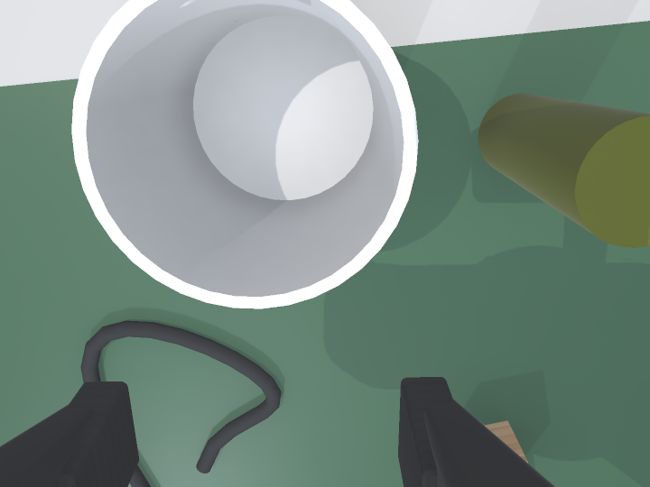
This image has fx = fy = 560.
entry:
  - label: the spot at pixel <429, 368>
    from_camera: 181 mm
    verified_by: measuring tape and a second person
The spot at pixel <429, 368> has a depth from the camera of 181 mm.
